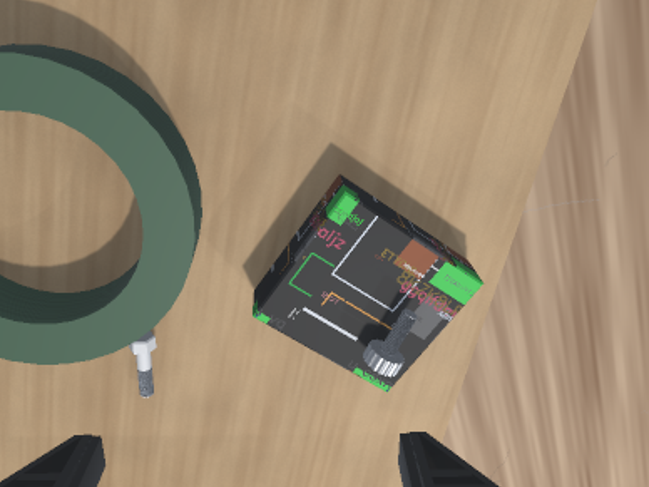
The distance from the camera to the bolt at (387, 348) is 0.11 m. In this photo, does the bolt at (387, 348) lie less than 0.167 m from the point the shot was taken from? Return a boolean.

True

